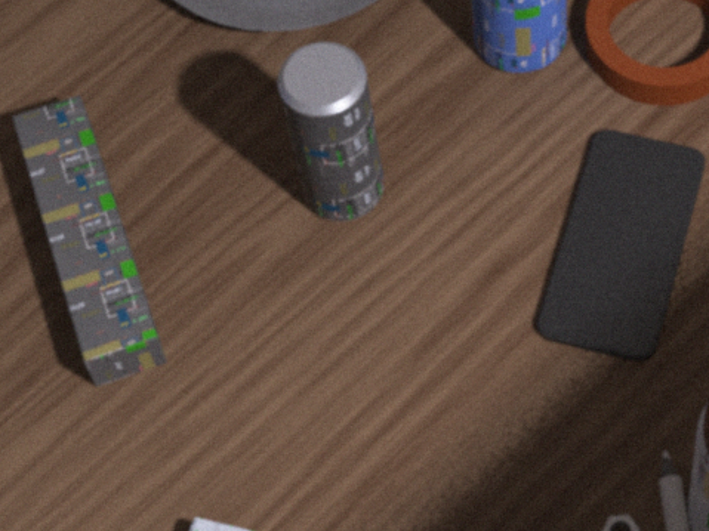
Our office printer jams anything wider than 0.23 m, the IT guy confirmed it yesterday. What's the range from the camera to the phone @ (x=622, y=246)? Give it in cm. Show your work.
Real size ≈ 7.6 cm
Edge pixels: (566, 229), (680, 260)
Size in the image = √((680 − 566)² + (260 − 229)²) = 118 px
Focal length ≈ 2000 px
Distance from the camera = focal length × real size ÷ size in the image = 2000 × 7.6 ÷ 118 = 128.8 cm
